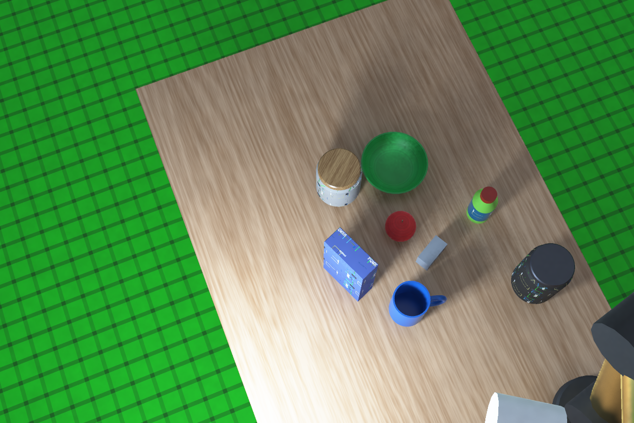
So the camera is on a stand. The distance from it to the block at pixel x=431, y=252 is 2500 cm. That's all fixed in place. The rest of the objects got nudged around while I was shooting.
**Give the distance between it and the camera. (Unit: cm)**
2500 cm can't be right. It looks like about 154 cm.

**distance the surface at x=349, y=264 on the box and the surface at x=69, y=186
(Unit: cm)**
132 cm

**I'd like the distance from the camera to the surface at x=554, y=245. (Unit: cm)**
143 cm

